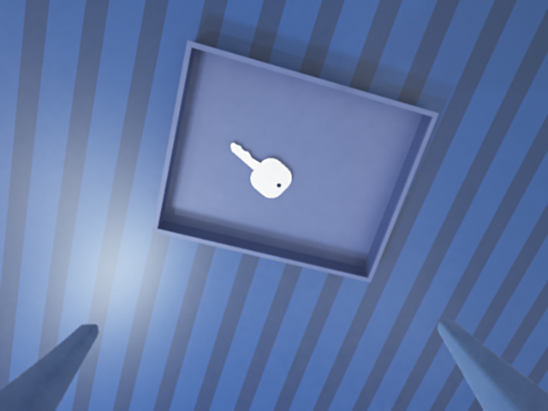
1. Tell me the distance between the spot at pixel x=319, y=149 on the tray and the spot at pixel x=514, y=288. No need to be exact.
8 inches.
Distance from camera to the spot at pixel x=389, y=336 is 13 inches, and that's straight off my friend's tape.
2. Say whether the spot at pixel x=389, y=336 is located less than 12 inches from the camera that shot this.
No.
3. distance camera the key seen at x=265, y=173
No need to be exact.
11 inches.
